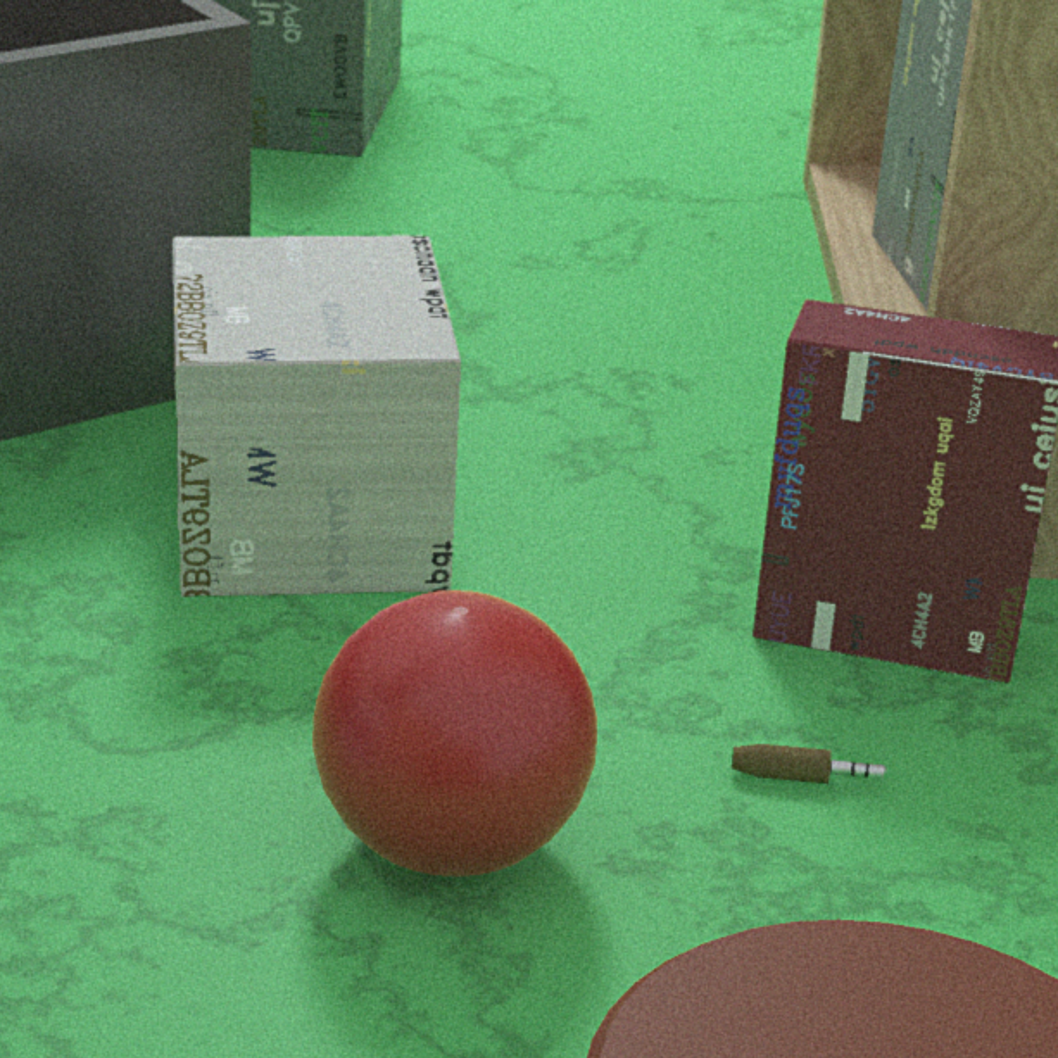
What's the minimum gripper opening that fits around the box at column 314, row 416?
around 7.6 centimetres
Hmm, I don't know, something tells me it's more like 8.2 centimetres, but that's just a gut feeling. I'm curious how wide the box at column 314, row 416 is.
around 7.6 centimetres
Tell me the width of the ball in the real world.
around 6.5 centimetres
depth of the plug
around 63.3 centimetres
